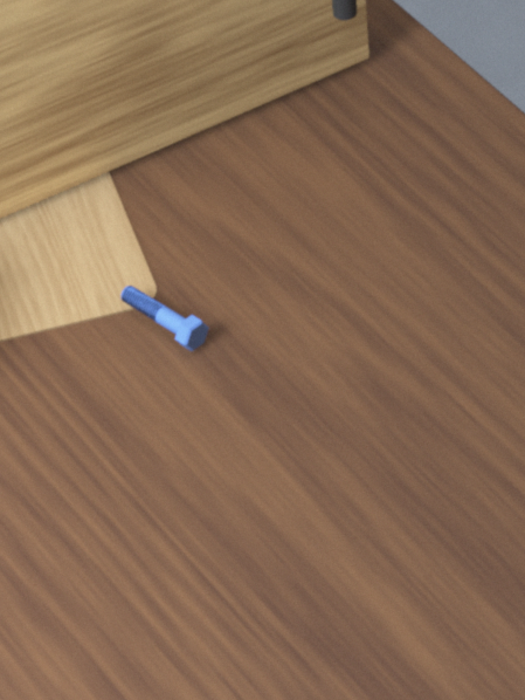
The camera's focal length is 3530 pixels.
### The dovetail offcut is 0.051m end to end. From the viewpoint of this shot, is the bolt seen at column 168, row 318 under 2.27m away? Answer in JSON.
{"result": true}

